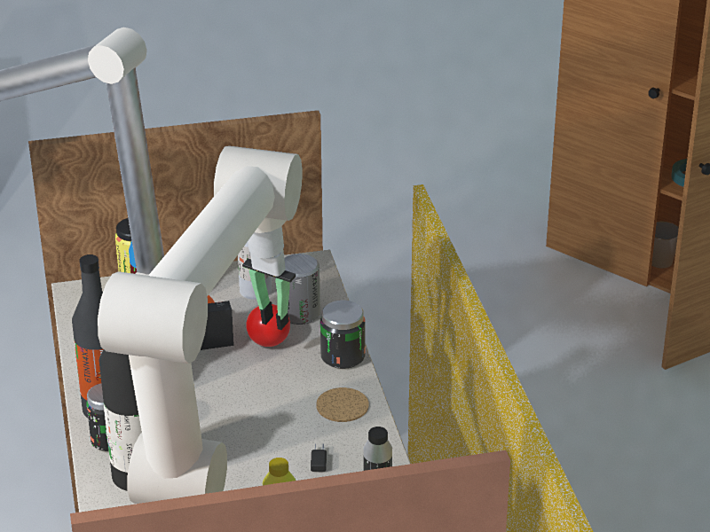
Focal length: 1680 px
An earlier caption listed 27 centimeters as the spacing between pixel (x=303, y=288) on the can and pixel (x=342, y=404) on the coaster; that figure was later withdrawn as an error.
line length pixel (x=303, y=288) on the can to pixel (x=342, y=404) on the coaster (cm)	26
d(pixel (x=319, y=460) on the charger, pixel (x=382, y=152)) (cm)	236
